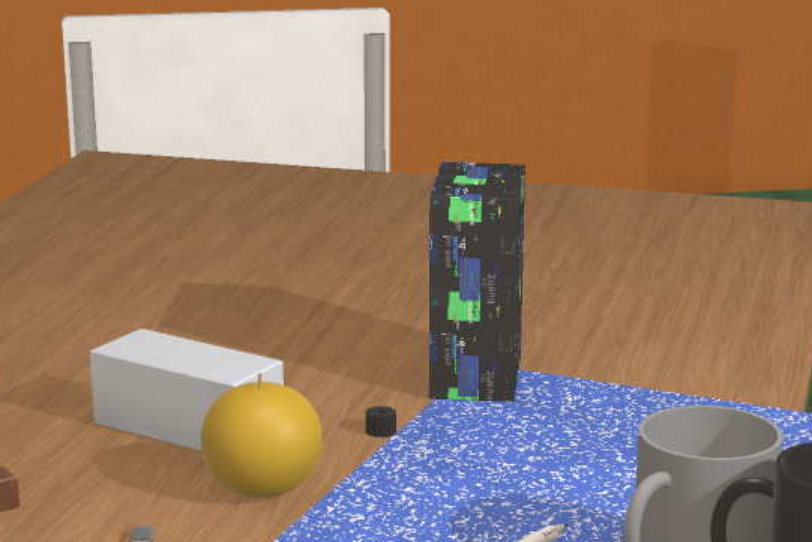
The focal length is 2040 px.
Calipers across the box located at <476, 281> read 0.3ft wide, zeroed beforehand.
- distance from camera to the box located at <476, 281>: 6.7ft.
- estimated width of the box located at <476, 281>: 0.3ft.
